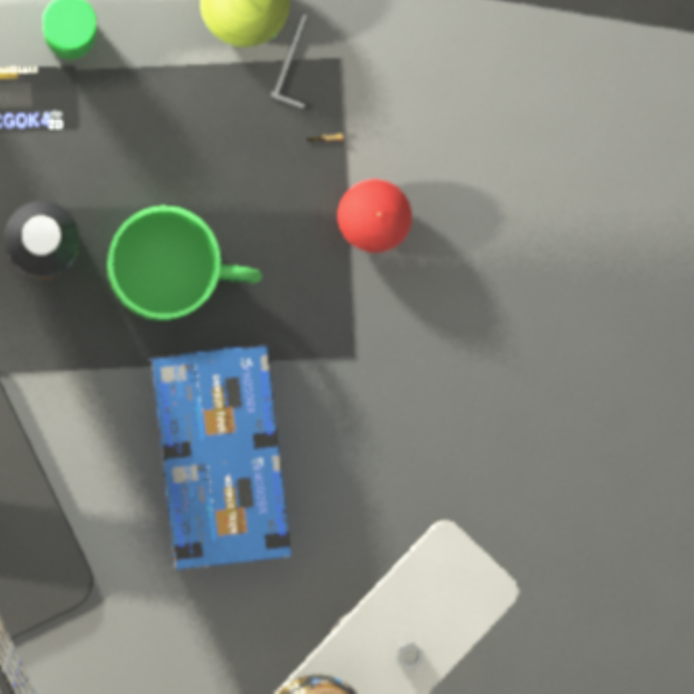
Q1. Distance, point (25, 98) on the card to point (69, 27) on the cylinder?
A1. Around 0.11 m, point to point.

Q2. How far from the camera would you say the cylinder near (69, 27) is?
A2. 2.91 m from the camera.

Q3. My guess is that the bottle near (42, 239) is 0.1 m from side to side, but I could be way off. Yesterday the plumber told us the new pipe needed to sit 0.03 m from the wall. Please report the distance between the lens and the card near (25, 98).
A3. Estimated at 3 m.

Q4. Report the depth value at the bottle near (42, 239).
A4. Around 2.83 m.

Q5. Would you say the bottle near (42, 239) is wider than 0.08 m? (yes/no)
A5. No

